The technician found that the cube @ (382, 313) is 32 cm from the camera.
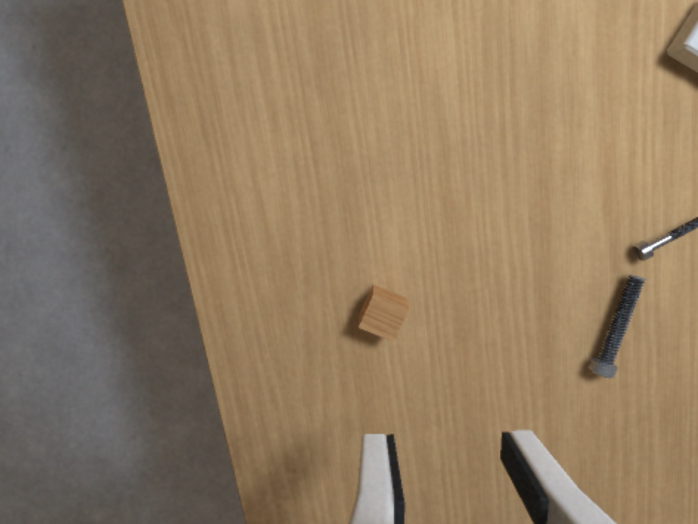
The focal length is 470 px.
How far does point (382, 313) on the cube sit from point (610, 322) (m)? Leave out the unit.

0.172

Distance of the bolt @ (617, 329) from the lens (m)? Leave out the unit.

0.331

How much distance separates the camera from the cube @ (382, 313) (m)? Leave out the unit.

0.32

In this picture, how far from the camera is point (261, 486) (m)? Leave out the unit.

0.381

